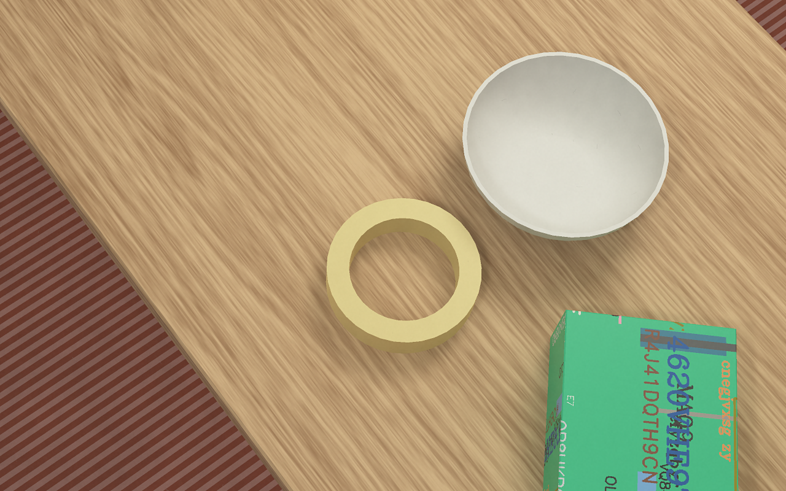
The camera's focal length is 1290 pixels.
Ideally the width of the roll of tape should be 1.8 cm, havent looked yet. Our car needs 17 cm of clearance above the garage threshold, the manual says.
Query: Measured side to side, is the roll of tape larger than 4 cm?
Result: yes
